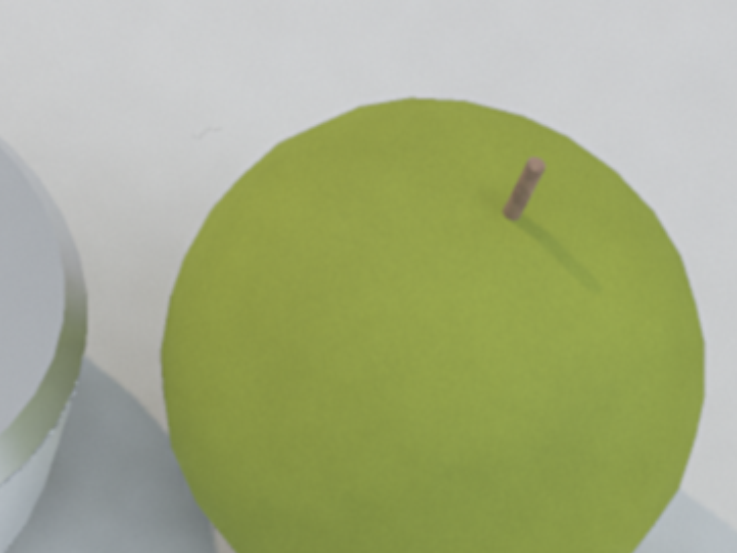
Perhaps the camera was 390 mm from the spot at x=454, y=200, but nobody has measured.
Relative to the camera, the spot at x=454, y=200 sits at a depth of 316 mm.
